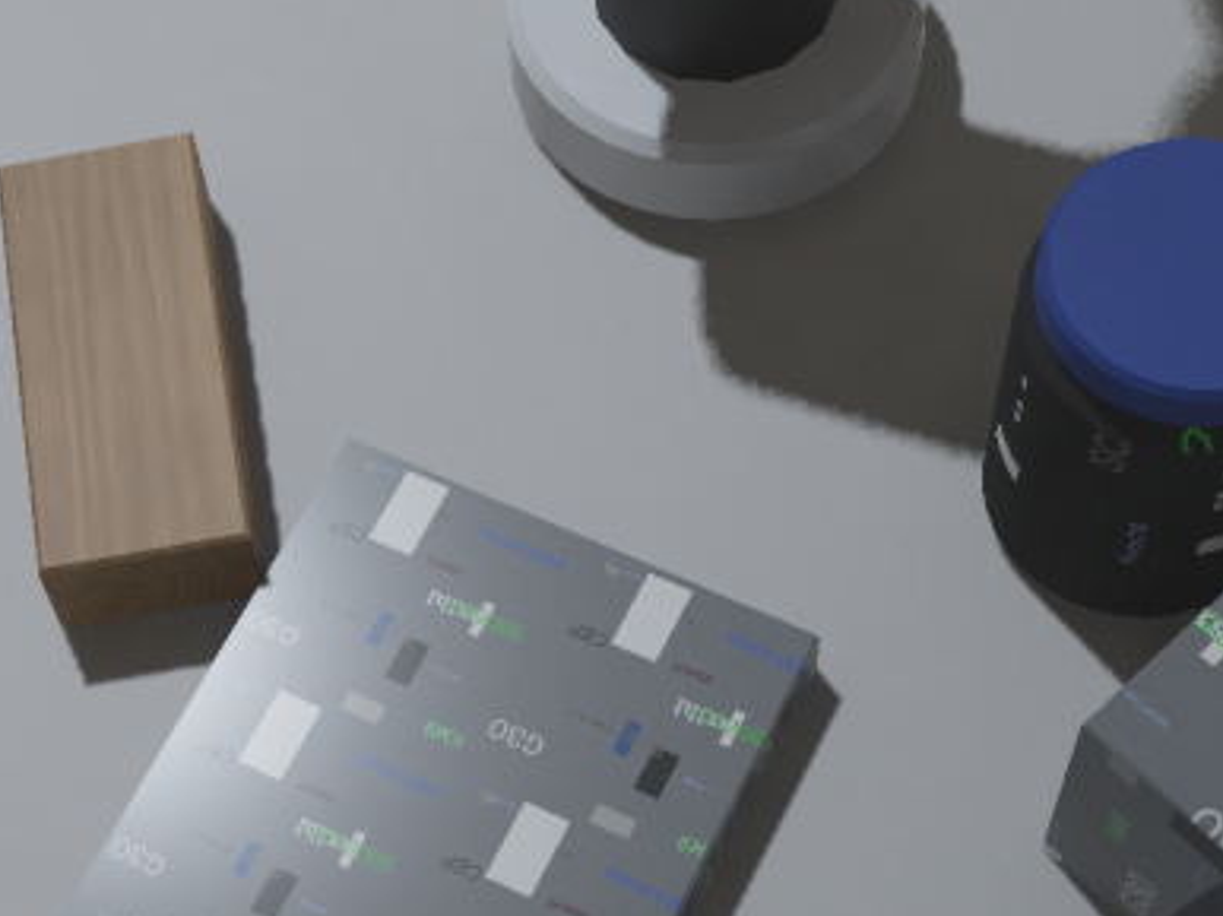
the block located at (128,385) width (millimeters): 58
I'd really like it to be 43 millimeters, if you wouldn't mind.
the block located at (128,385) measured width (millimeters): 58
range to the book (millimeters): 704
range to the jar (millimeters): 638
